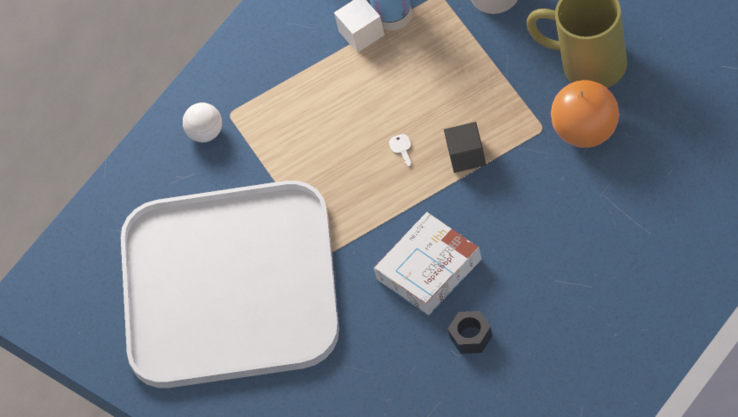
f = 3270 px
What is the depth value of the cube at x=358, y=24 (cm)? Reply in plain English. The range from the camera to the cube at x=358, y=24 is 357cm.
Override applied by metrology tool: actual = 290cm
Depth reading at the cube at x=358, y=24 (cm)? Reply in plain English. The cube at x=358, y=24 has a depth from the camera of 290cm.
